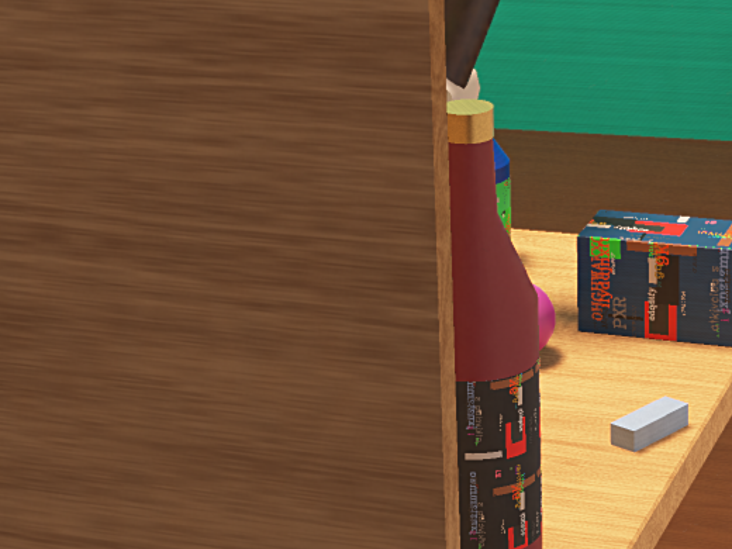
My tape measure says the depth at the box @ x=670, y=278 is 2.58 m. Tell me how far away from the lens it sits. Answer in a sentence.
In camera coordinates, the box @ x=670, y=278 has a depth of 2.58 m.
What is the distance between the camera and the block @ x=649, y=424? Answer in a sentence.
Measured from the camera, the block @ x=649, y=424 is 2.37 m away.
